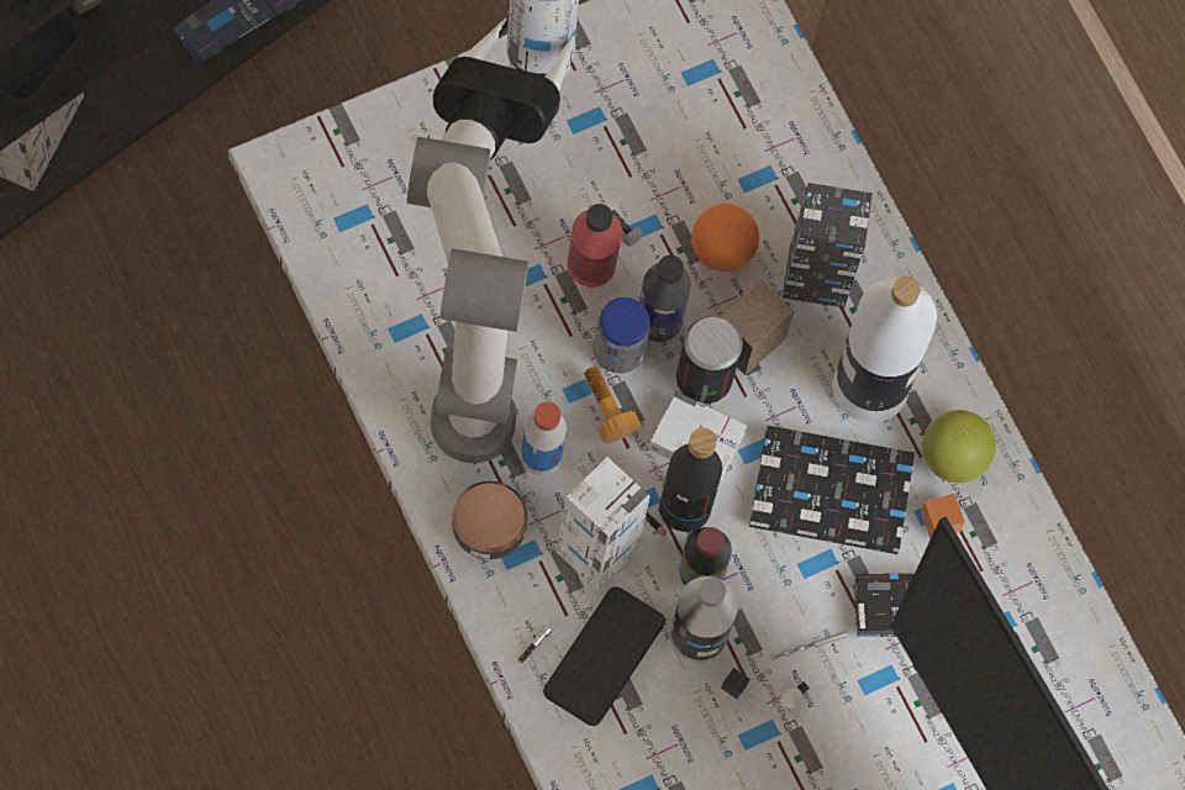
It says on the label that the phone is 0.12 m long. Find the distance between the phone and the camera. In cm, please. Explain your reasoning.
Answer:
Real span = 12.0 cm (your figure)
Endpoints: (567, 711), (641, 601)
Span in pixels = √((641 − 567)² + (711 − 601)²) = 133 px
Focal length ≈ 3930 px
Depth = focal length × real span ÷ span in pixels = 3930 × 12.0 ÷ 133 = 354.6 cm
